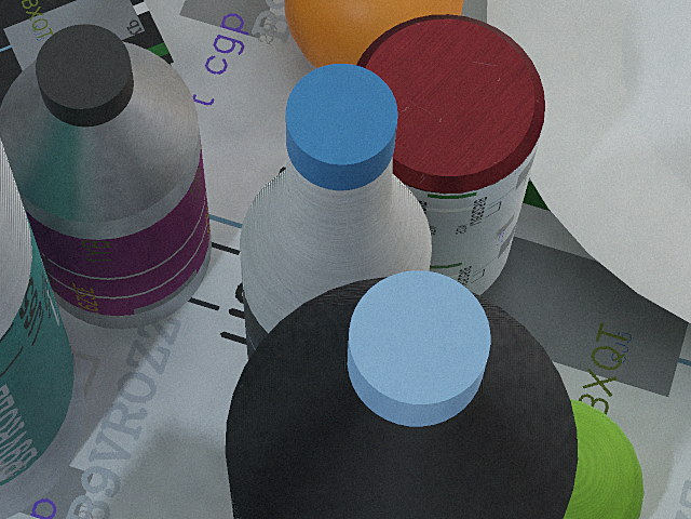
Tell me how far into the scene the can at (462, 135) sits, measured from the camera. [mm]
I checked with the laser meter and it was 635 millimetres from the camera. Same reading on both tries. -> 635
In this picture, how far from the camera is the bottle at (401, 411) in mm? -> 409
